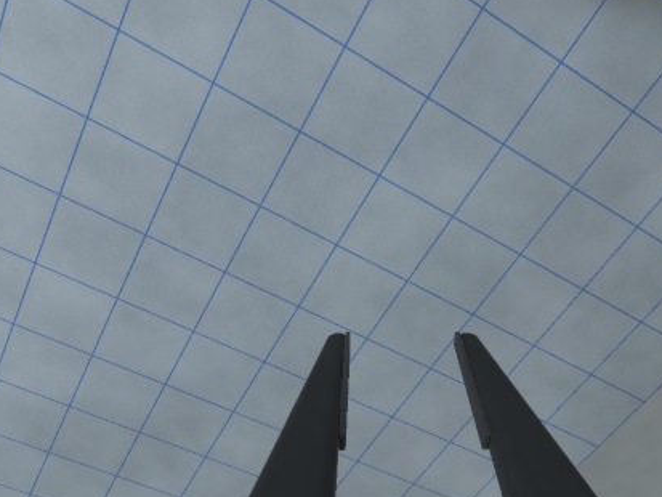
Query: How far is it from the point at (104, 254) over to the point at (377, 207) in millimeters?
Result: roughly 109 mm
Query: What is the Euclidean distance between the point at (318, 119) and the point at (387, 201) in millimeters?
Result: 40 mm or so.
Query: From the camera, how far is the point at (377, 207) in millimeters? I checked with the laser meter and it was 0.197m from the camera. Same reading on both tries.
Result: The depth is 197 mm.
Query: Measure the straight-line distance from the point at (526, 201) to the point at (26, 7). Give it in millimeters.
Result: It comes to 199 mm.
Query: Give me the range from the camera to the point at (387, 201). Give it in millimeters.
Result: The depth is 195 mm.
